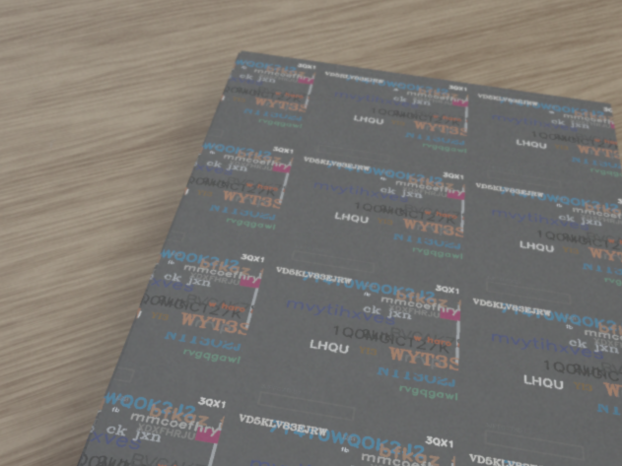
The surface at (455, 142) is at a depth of 36.3 cm.
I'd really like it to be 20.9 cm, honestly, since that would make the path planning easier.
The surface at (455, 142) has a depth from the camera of 36.3 cm.
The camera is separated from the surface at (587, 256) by 32.1 cm.
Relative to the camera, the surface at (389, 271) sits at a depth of 30.7 cm.
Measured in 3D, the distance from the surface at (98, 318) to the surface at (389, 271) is 8.7 cm.
